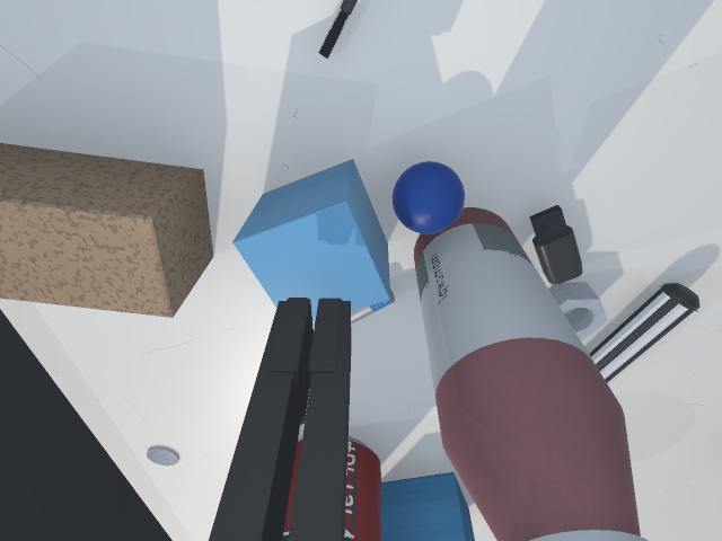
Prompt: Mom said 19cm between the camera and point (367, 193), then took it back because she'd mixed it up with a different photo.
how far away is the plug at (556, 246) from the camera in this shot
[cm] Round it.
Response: Around 16cm

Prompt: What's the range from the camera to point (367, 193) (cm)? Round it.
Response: Around 16cm

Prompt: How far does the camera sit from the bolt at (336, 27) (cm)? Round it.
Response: Around 12cm

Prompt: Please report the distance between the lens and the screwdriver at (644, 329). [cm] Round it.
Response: Around 18cm

